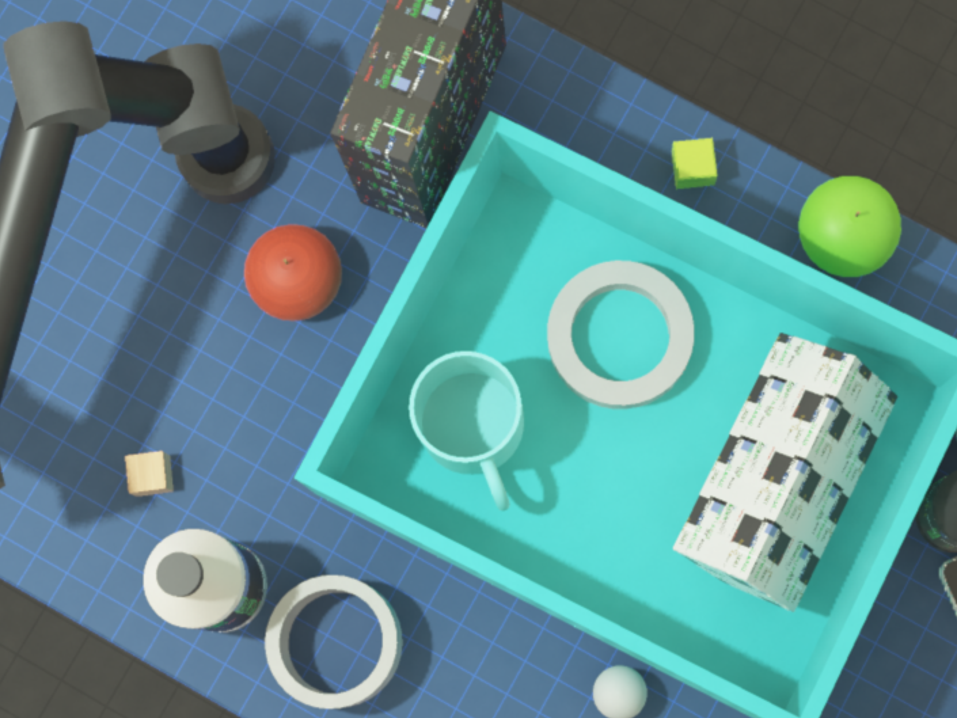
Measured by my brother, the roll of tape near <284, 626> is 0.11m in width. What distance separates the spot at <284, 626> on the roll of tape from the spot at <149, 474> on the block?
I get 0.17m.

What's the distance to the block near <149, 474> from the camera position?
Depth: 1.66m.

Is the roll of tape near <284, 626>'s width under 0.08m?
No.

